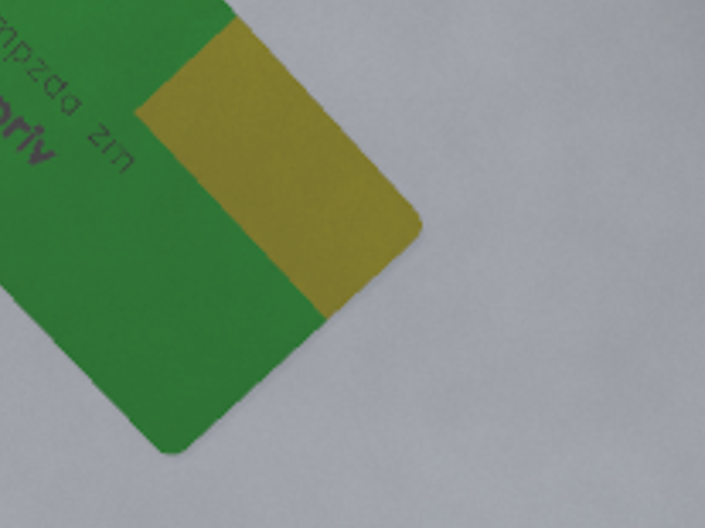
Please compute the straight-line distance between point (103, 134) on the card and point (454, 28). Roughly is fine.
0.06 m
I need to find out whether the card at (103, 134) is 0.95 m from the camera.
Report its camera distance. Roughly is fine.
0.19 m
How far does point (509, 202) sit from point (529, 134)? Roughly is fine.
0.01 m
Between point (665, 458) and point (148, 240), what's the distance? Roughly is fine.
0.09 m
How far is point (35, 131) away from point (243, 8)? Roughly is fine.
0.04 m
